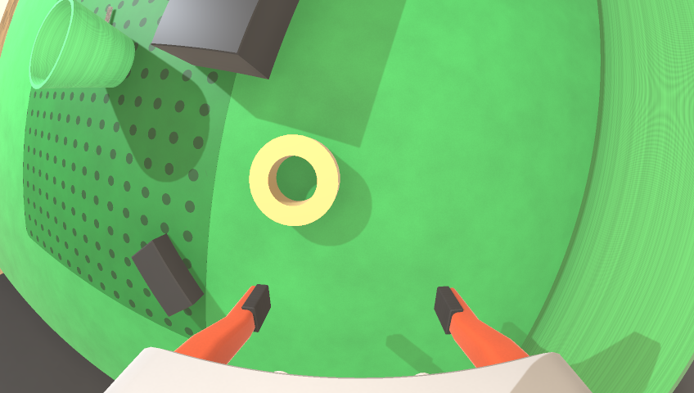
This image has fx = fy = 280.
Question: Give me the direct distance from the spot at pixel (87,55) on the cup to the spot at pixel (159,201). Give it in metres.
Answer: 0.137 m

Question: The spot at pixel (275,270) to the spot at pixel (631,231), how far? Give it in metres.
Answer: 0.29 m

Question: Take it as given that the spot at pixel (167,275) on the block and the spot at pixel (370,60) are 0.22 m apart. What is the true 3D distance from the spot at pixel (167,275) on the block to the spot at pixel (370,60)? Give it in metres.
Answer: 0.22 m

